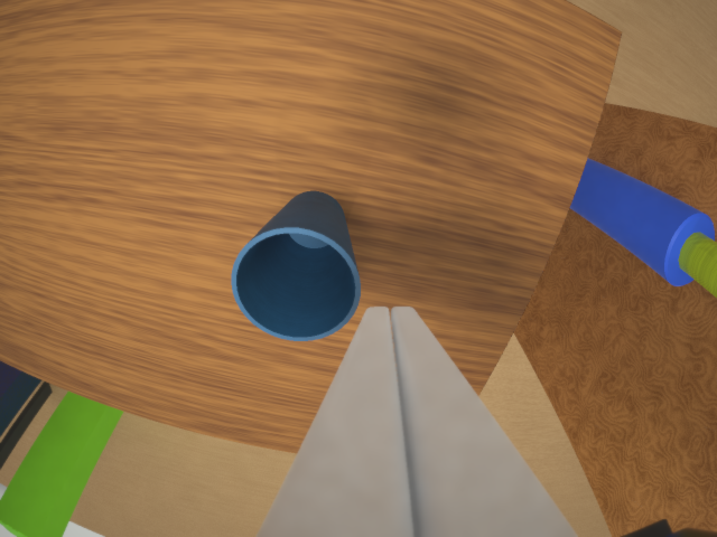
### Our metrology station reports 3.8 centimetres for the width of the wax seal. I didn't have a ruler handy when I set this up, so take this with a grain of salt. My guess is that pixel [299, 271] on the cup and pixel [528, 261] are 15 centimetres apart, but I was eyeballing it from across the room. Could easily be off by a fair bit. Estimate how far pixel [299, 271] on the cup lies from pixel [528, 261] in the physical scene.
20.5 centimetres

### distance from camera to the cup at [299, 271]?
27.7 centimetres

